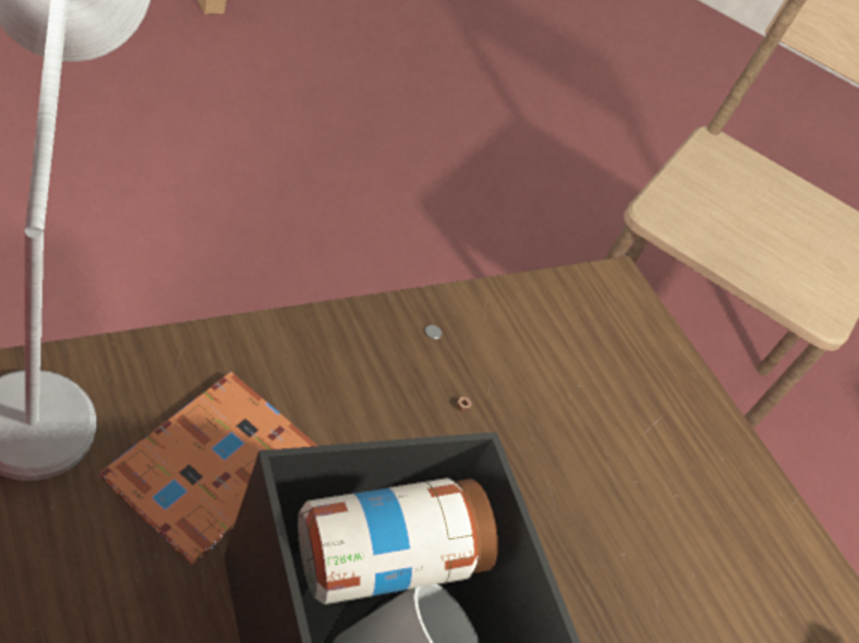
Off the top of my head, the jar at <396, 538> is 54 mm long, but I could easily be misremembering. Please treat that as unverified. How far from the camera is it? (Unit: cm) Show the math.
Actual span ≈ 14.0 cm
Opposite edges: (301, 555), (493, 523)
Span in the image = √((493 - 301)² + (555 - 523)²) = 195 px
Focal length ≈ 1060 px
Distance from the camera = focal length · actual span / span in the image = 1060 · 14.0 / 195 = 76.1 cm
